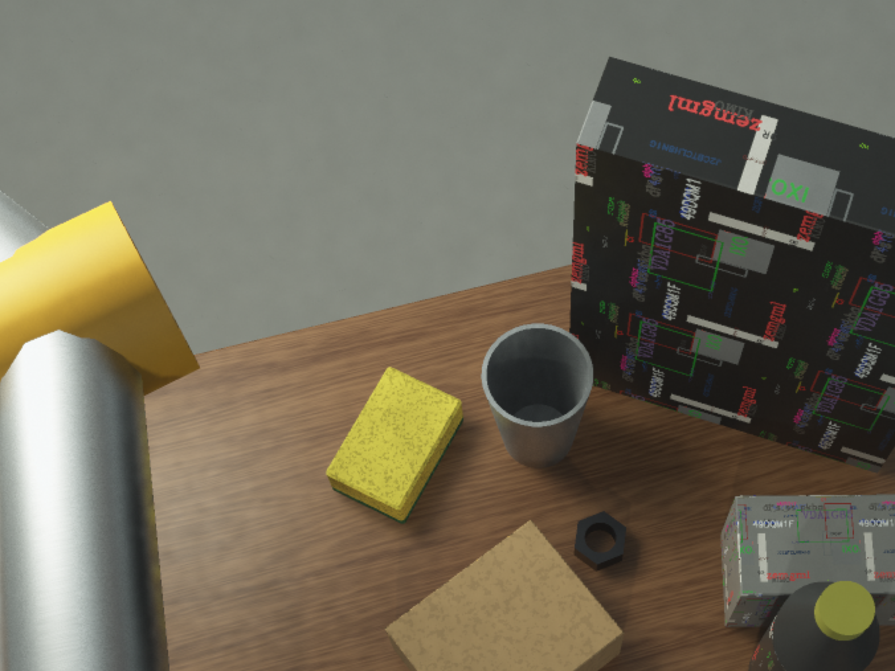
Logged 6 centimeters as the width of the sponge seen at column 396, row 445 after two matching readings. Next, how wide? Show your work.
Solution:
Physical span ≈ 6.0 cm (your figure)
There's nothing to calculate: the width is 6.0 cm.
